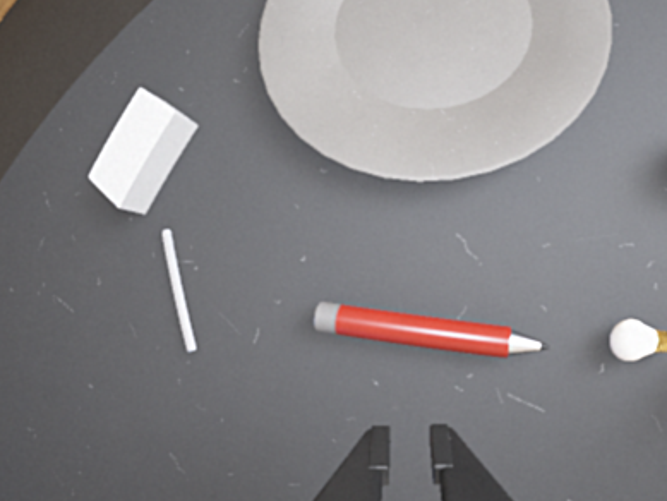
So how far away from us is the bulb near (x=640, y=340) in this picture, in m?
0.197 metres
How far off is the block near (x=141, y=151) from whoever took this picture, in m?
0.288 metres
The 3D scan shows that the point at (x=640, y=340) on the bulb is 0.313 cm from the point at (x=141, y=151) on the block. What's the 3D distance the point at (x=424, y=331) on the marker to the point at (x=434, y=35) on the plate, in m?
0.176 metres
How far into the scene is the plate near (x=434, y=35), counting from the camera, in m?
0.262 metres
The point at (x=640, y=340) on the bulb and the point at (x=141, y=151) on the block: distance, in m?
About 0.313 metres, going by the photo. Is 0.313 cm a typo?
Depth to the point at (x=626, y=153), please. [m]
0.225 metres
